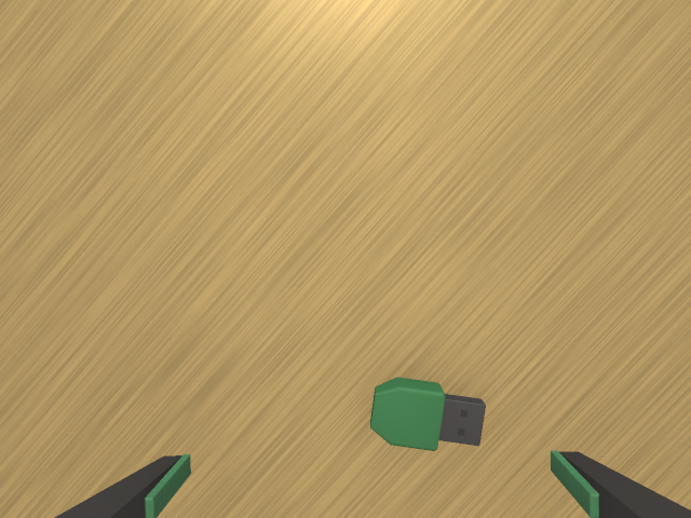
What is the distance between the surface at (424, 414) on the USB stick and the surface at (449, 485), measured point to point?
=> 2.8 centimeters
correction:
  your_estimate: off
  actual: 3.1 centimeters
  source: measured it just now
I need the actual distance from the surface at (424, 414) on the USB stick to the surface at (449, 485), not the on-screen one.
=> 3.1 centimeters
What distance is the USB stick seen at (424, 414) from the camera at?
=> 12.3 centimeters
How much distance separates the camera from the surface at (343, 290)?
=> 13.3 centimeters
